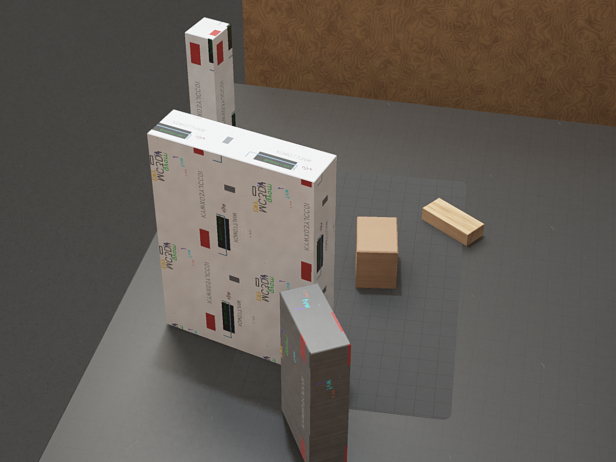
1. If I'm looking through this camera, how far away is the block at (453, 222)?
Roughly 1.421 meters.
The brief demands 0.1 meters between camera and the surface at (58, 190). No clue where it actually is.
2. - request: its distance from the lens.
Roughly 2.531 meters.
